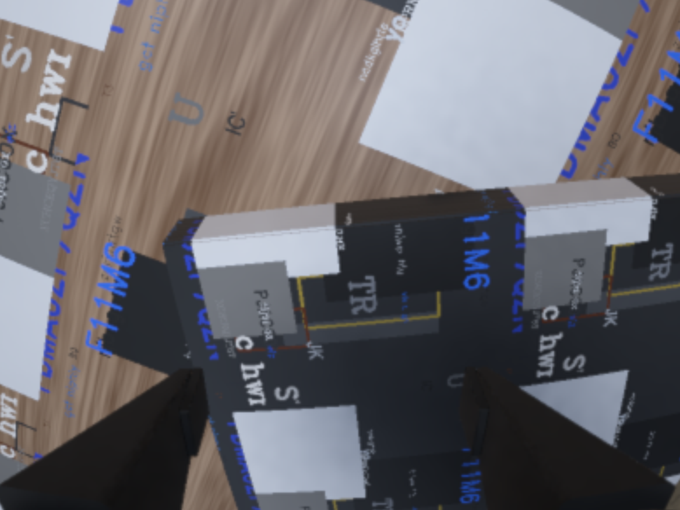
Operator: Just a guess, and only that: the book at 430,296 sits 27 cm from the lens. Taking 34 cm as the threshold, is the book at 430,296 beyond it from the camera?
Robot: No.
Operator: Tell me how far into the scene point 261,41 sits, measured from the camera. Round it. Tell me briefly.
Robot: About 20 cm.
